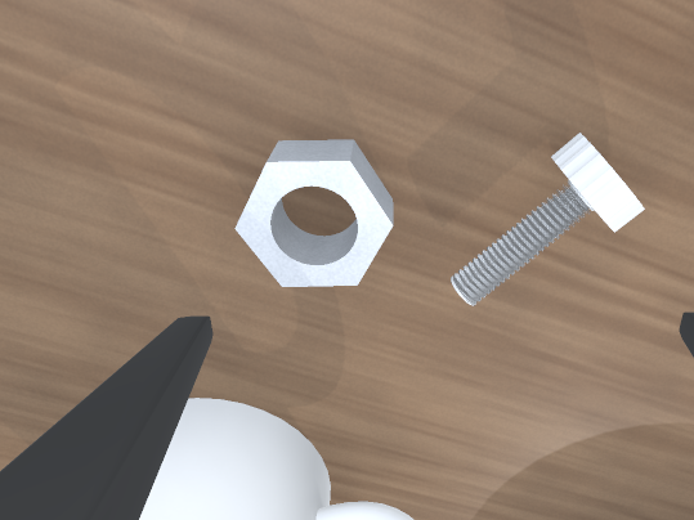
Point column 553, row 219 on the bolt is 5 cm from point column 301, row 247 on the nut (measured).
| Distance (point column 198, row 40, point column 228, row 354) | 7 cm |
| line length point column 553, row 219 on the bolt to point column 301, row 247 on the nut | 5 cm |
